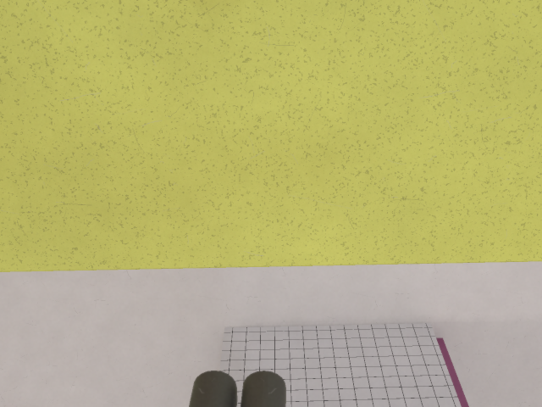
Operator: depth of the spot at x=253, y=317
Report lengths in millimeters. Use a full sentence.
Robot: The z-distance from the camera to the spot at x=253, y=317 is 1536 millimetres.
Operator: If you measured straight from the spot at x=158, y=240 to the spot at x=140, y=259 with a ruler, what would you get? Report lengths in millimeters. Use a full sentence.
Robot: A string stretched from the spot at x=158, y=240 to the spot at x=140, y=259 would measure 18 millimetres.
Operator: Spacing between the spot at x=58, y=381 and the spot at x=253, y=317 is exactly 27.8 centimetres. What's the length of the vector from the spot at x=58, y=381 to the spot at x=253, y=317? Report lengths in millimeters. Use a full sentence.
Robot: The direct distance between the spot at x=58, y=381 and the spot at x=253, y=317 works out to 278 millimetres.
